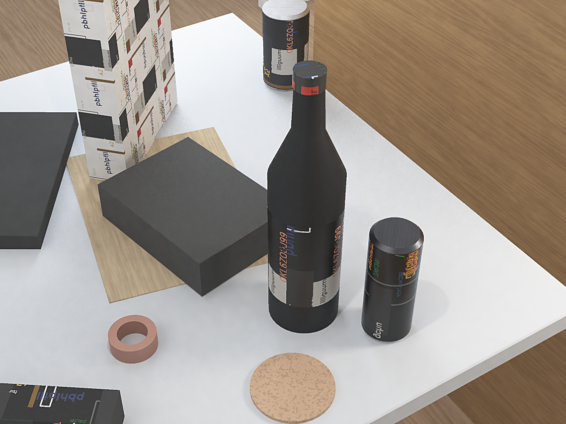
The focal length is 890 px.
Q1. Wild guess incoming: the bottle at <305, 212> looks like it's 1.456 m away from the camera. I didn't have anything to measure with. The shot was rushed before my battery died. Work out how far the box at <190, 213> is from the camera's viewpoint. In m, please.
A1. 1.003 m.

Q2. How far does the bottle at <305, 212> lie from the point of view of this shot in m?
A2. 0.827 m.

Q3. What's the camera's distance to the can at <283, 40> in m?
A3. 1.231 m.

